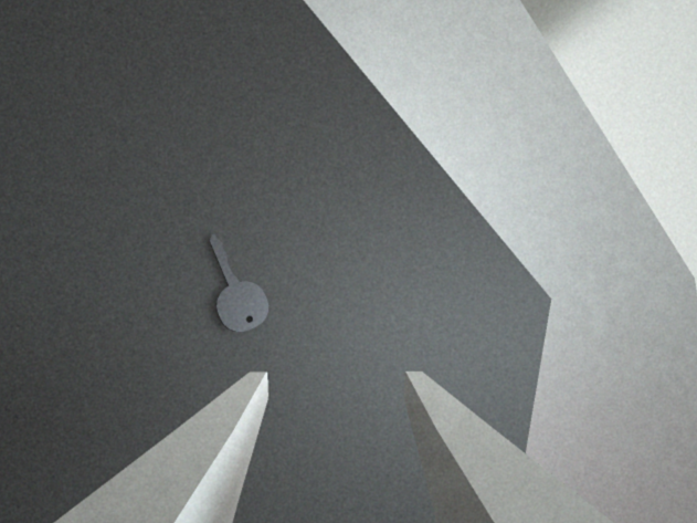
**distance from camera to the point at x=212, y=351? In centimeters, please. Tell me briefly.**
Maybe 15.5 centimetres.

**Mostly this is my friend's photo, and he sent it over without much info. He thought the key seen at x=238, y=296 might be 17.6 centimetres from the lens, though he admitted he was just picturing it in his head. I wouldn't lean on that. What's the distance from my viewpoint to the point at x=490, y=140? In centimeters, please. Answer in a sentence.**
I'd say 191.5 centimetres.

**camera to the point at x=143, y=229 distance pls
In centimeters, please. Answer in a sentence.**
I'd say 15.2 centimetres.

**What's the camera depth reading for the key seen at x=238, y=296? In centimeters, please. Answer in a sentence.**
It's about 16.5 centimetres away.

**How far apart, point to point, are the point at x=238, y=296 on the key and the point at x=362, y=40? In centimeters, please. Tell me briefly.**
About 173.3 centimetres, straight-line.

